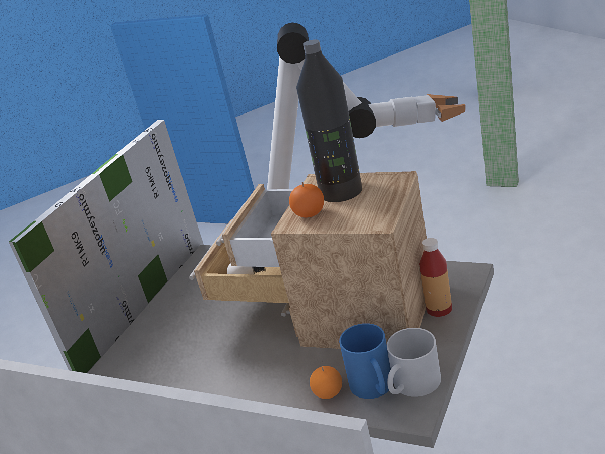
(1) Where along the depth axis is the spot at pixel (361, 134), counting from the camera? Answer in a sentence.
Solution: The range from the camera to the spot at pixel (361, 134) is 161 centimetres.
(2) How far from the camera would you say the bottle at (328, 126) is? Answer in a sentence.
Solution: The z-distance from the camera to the bottle at (328, 126) is 143 centimetres.
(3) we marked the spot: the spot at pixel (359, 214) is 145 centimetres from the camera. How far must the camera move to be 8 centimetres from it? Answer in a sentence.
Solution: Going by the figure you gave, it's 137 centimetres.
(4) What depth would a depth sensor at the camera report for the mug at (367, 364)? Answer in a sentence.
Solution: The mug at (367, 364) is at a depth of 138 centimetres.
